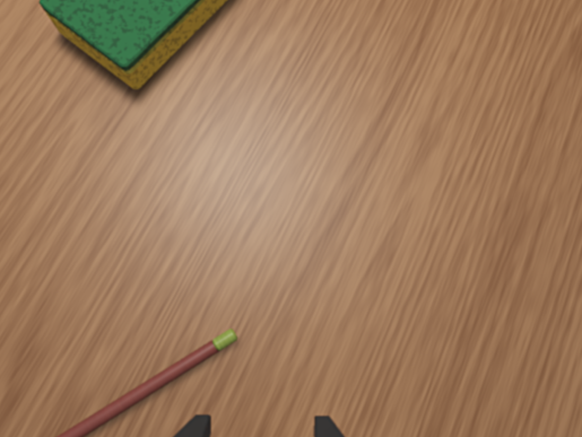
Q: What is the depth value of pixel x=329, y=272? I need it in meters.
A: 0.252
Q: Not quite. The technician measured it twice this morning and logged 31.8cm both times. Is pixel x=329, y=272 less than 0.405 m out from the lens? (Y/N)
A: Y
